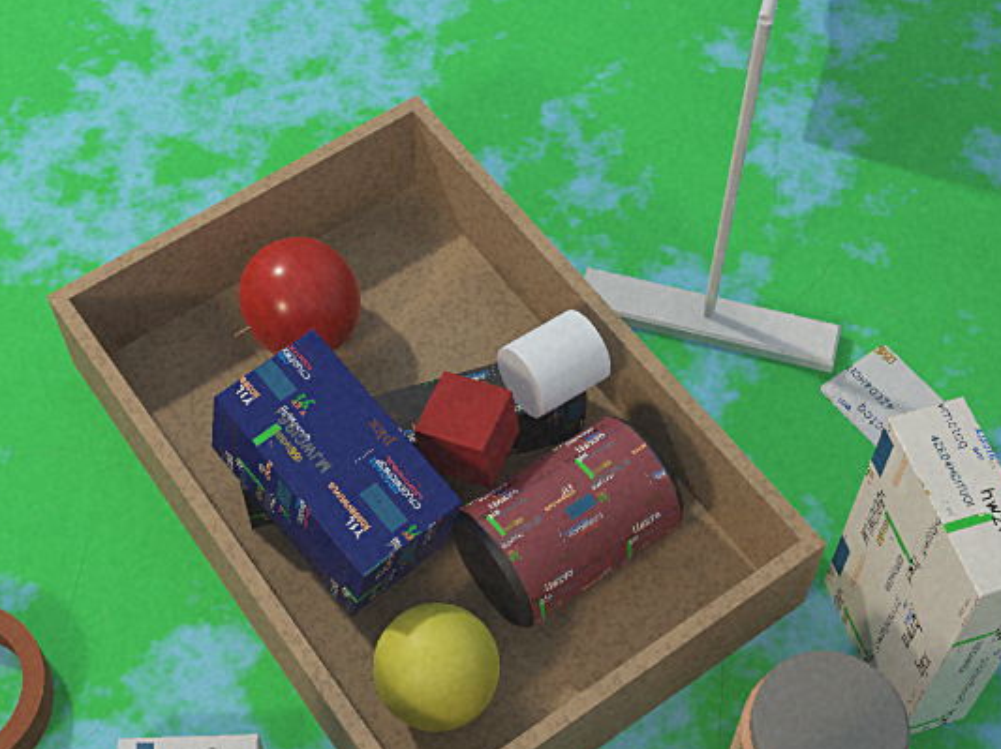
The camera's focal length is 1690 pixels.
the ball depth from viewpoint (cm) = 85.8
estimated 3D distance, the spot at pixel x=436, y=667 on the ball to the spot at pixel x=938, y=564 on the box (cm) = 25.3
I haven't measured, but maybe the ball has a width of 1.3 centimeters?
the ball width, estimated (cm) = 6.4
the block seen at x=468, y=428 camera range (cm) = 90
